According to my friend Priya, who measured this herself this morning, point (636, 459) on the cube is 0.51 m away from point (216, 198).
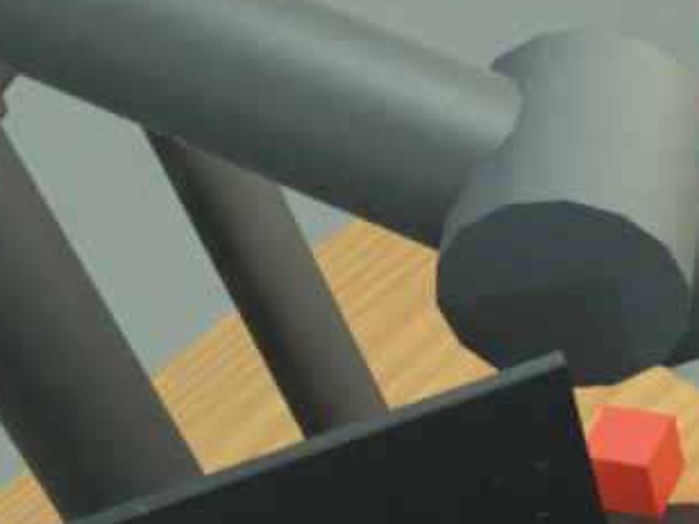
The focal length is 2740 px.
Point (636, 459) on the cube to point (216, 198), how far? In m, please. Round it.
0.51 m
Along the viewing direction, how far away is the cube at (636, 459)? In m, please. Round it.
2.11 m
